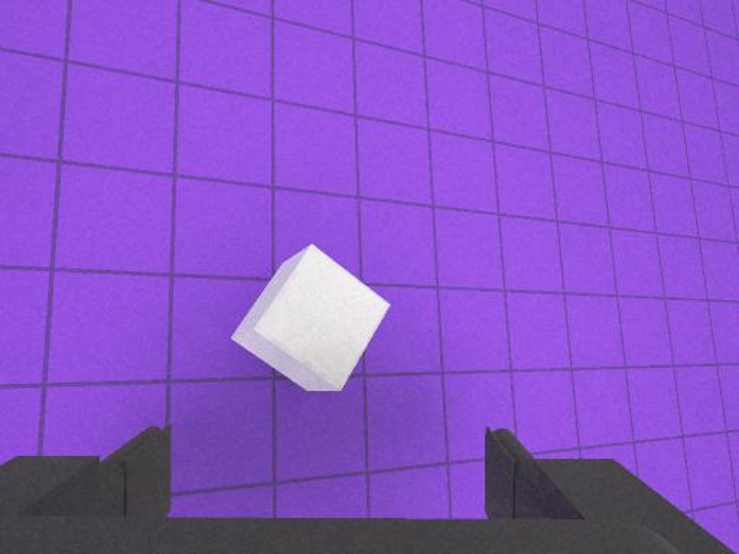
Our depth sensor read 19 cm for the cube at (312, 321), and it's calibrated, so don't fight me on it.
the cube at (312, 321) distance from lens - 19 cm
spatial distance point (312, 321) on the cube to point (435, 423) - 9 cm
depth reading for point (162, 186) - 21 cm
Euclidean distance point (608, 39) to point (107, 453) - 34 cm
